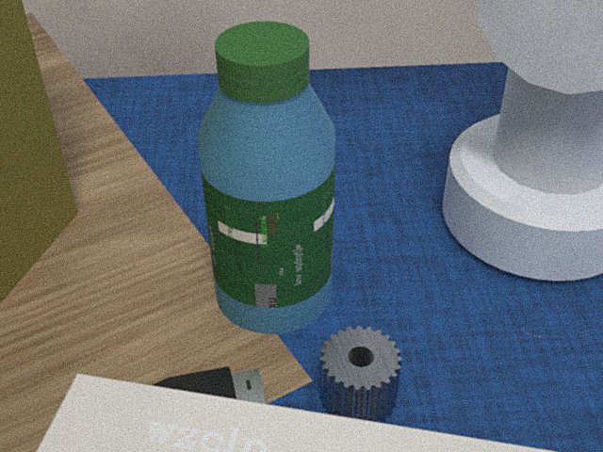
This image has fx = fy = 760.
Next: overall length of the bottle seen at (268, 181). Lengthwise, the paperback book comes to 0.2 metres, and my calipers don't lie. 0.118 metres end to end.
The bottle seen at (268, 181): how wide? Somewhere near 0.045 metres.
